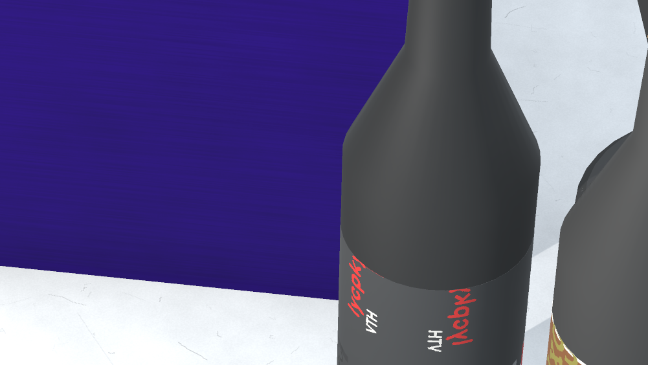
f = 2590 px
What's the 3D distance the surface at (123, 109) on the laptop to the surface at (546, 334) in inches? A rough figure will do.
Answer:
~9 inches
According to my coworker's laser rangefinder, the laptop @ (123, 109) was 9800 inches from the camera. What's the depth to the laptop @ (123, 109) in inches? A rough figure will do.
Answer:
It looks closer to 44 inches, so I'd double-check that 9800 inches.
